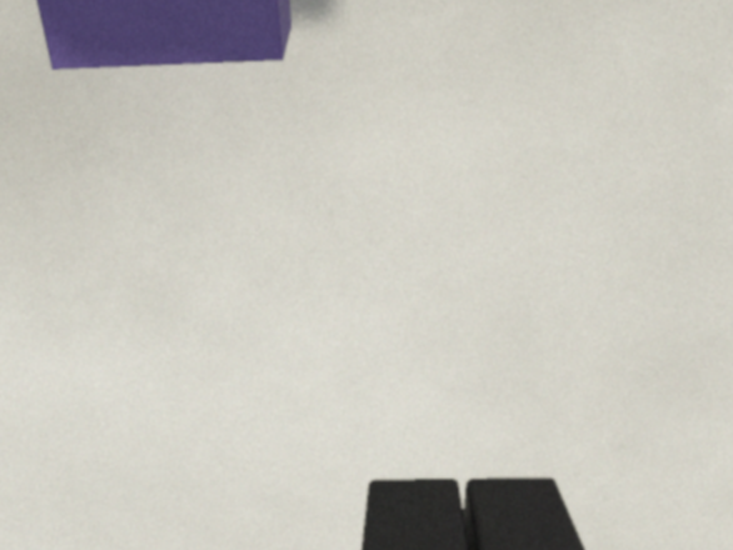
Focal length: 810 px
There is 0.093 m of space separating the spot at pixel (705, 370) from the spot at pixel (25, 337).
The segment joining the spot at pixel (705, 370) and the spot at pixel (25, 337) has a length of 0.093 m.
